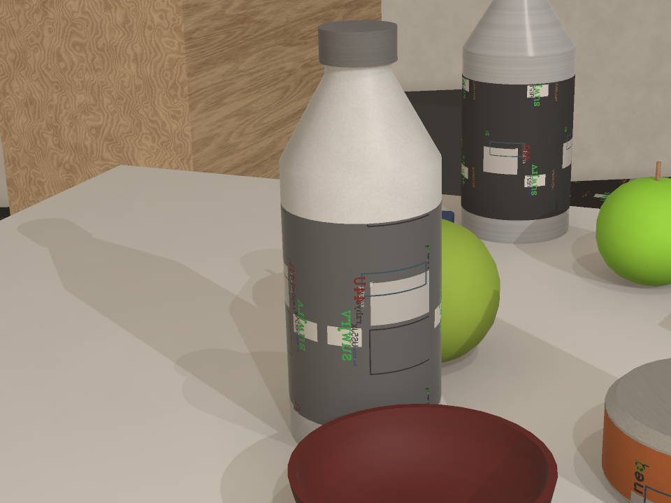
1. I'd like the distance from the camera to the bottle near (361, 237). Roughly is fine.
17 inches
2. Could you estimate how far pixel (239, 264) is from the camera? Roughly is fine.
27 inches
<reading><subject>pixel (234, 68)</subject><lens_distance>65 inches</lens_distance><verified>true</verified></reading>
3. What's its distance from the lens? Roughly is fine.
65 inches
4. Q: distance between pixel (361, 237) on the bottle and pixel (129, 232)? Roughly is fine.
13 inches
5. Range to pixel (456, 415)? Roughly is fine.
17 inches
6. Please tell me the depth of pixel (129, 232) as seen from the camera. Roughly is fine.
29 inches
